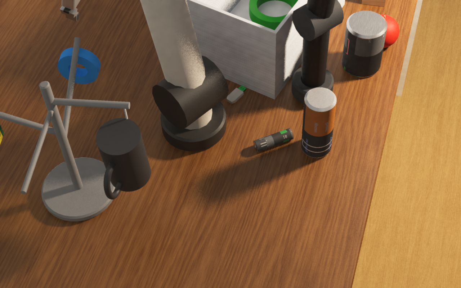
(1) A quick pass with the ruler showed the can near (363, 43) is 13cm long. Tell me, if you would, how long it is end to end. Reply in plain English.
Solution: 13cm end to end.
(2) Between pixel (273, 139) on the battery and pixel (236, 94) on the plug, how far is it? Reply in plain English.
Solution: I get 14cm.
